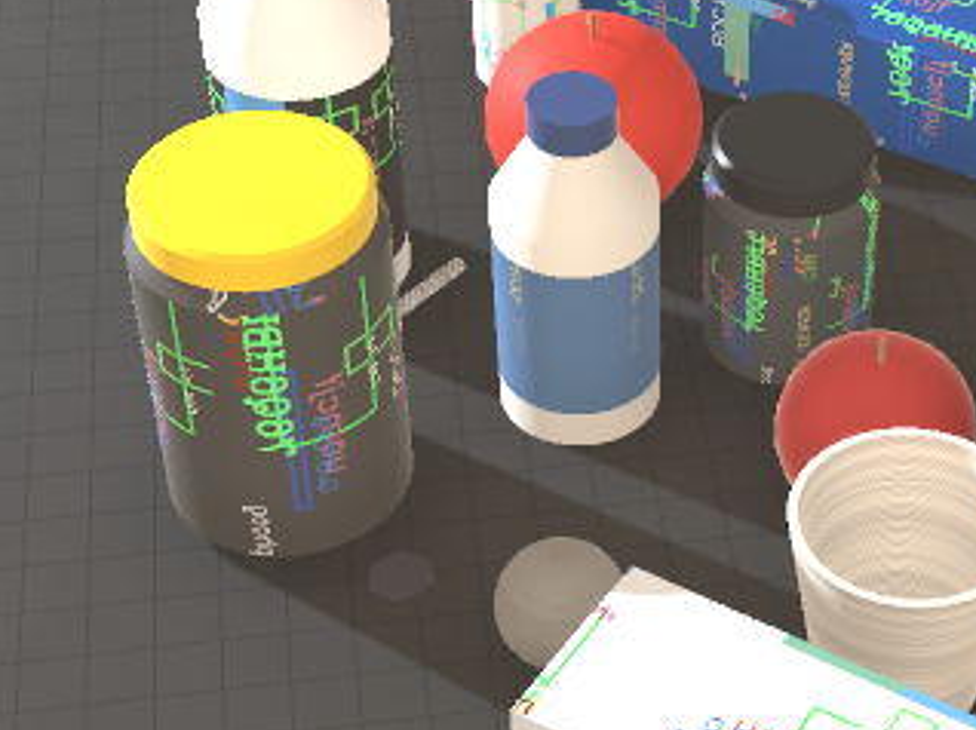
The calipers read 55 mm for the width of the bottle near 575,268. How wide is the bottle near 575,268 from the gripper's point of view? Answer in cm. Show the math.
True size ≈ 5.5 cm (from the question)
Answer: 5.5 cm
